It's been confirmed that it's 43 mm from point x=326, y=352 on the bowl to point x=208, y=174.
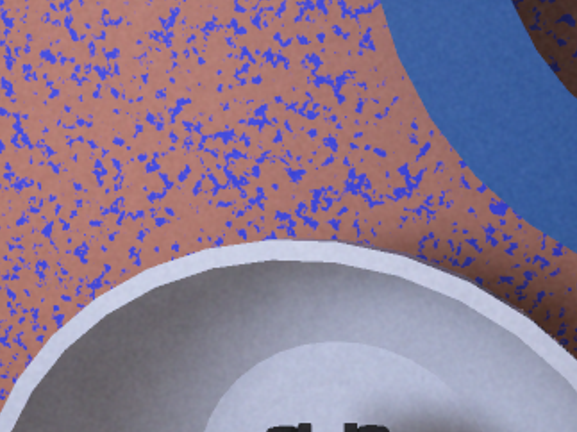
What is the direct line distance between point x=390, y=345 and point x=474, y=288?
approx. 45 mm
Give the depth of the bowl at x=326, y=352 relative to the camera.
approx. 162 mm
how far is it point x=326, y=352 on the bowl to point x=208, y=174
43 mm
